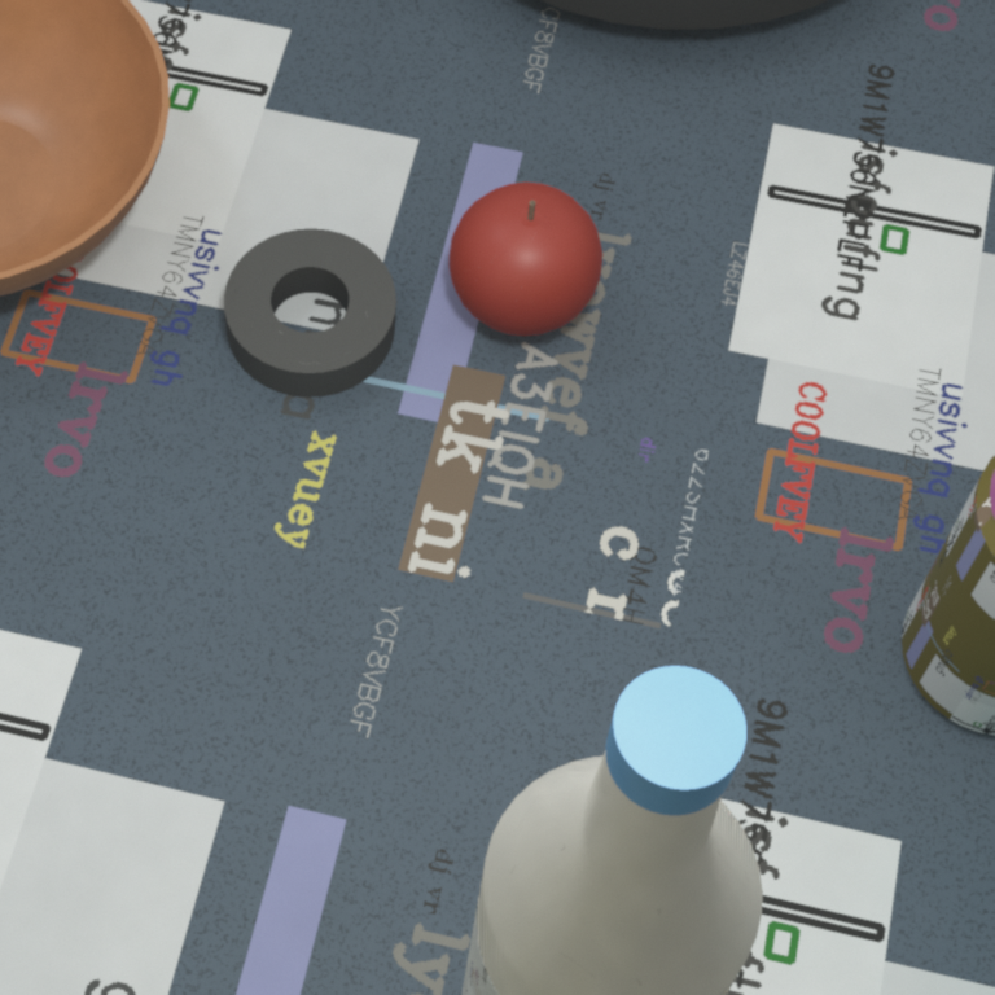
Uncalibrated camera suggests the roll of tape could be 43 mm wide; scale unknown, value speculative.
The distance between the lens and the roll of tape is 866 mm.
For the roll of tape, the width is 69 mm.
